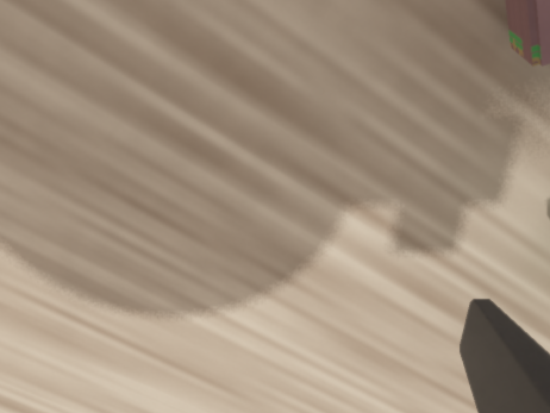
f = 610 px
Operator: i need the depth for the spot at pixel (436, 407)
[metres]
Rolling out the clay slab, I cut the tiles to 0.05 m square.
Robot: 0.156
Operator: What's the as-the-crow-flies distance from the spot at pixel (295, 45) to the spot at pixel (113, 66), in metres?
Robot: 0.032
